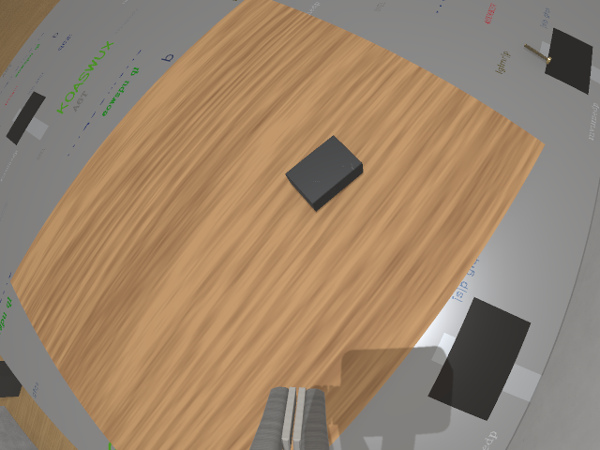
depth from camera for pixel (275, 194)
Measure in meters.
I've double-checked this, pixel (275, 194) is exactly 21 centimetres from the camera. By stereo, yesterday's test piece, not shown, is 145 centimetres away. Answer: 0.21 m
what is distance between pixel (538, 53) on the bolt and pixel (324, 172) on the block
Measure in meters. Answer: approx. 0.178 m
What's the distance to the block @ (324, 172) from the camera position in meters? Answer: approx. 0.194 m
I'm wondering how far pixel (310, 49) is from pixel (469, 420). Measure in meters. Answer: approx. 0.25 m
